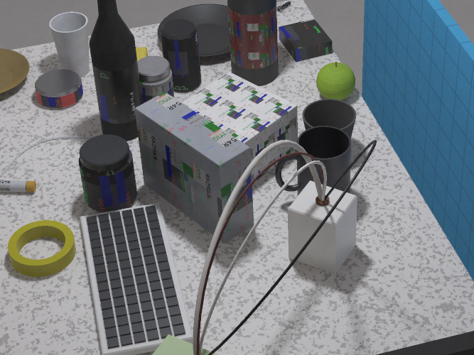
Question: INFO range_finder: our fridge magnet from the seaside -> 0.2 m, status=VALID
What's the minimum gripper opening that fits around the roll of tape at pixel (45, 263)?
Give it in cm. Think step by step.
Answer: Distance from the camera ≈ 179.0 cm
Endpoints: (9, 256), (74, 240)
Size in pixels = √((74 - 9)² + (256 - 240)²) = 67 px
Focal length ≈ 1160 px
Real size = distance from the camera · size in pixels / focal length = 179.0 · 67 / 1160 = 10.3 cm
